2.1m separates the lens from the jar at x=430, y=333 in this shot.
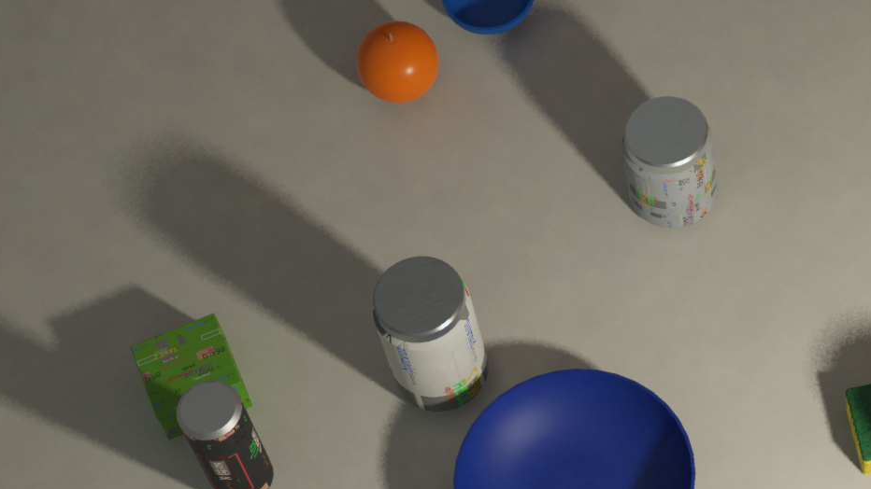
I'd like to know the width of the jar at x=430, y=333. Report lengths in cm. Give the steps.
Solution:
Depth = 210.0 cm (from the question)
Opposite edges: (384, 349), (475, 318)
Size in the image = √((475 - 384)² + (349 - 318)²) = 96 px
Focal length ≈ 2560 px
Actual size = depth · size in the image / focal length = 210.0 · 96 / 2560 = 7.9 cm
